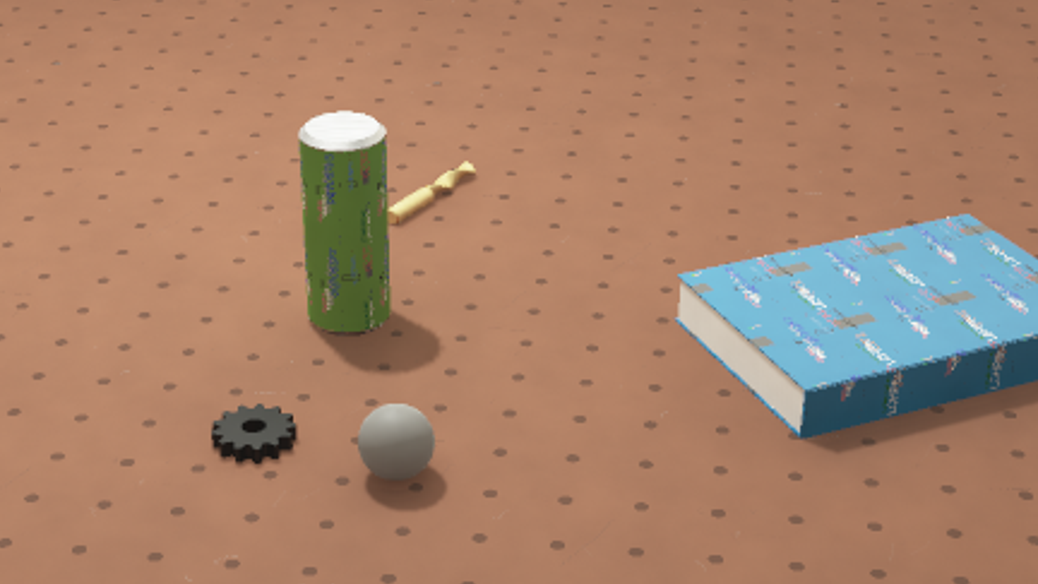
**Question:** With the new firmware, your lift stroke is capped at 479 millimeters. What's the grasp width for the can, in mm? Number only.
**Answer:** 52

